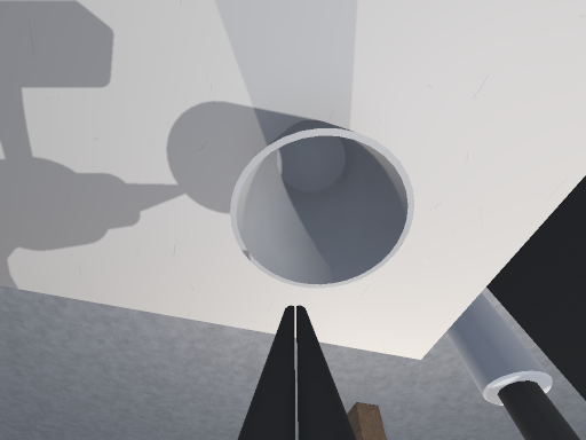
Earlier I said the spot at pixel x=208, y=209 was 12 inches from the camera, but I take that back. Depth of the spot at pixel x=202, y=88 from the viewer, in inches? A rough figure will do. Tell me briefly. The camera is separated from the spot at pixel x=202, y=88 by 7 inches.
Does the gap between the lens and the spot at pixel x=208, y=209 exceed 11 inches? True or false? false
